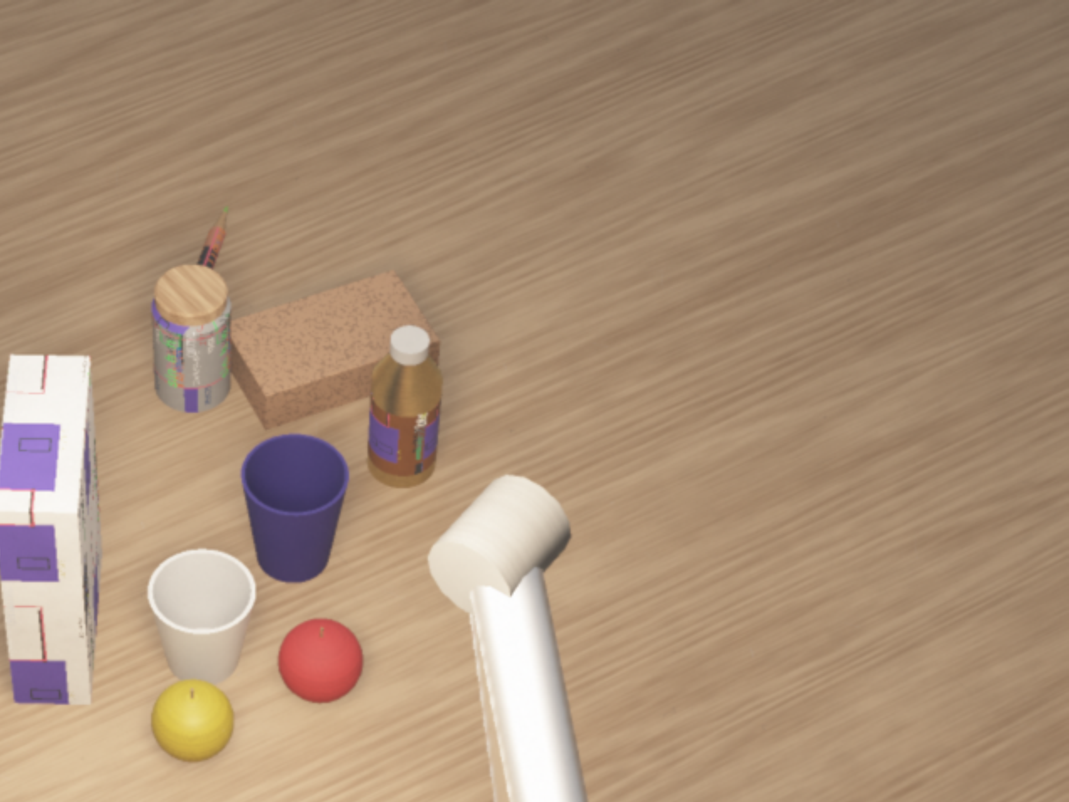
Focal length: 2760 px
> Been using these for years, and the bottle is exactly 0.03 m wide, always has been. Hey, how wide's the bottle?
0.03 m.
